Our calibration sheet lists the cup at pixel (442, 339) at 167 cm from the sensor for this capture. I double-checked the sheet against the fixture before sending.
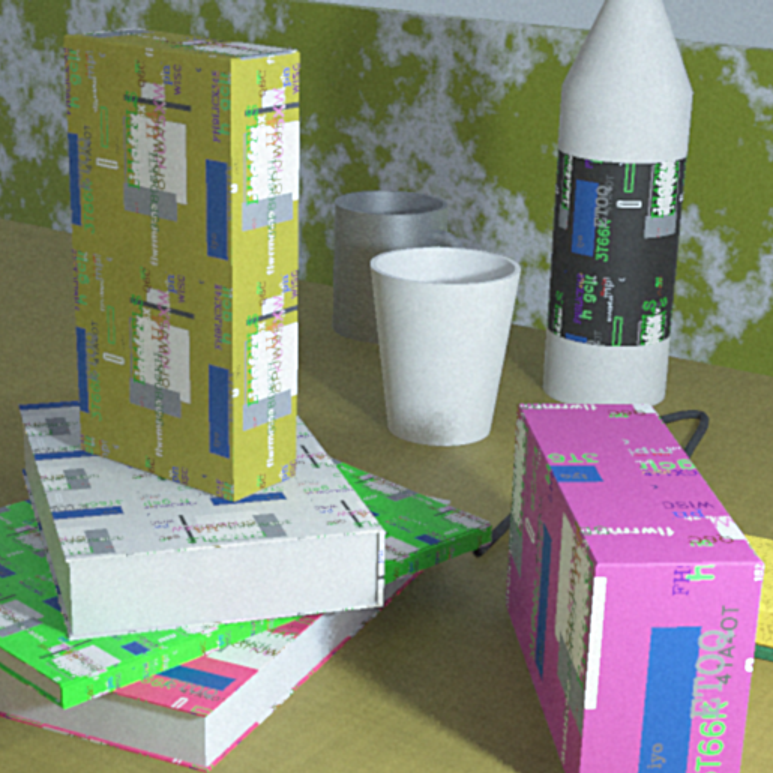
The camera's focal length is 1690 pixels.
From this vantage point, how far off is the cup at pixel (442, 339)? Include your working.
Depth = 167.0 cm, as given
There's nothing to calculate: the depth is 167.0 cm.
